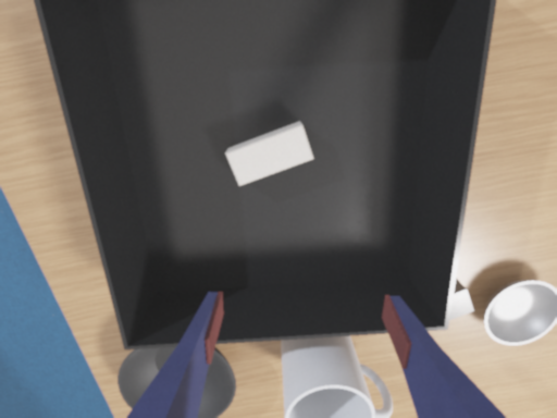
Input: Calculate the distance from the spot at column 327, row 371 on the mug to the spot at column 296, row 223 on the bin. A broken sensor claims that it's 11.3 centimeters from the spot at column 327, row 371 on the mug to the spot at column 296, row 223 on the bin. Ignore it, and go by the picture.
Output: 14.6 centimeters
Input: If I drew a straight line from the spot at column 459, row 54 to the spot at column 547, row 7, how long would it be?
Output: 12.4 centimeters
